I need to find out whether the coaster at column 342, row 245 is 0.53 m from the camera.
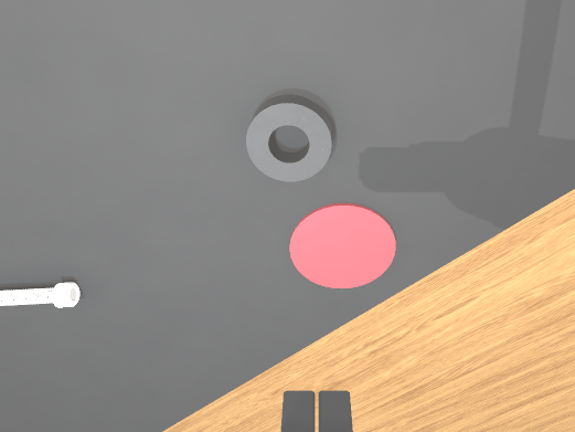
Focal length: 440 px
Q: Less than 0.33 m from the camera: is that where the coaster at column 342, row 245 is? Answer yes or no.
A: no
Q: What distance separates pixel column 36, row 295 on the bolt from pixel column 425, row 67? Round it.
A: 0.42 m
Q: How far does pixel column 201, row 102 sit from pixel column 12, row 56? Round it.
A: 0.14 m
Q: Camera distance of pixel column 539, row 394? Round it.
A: 1.53 m
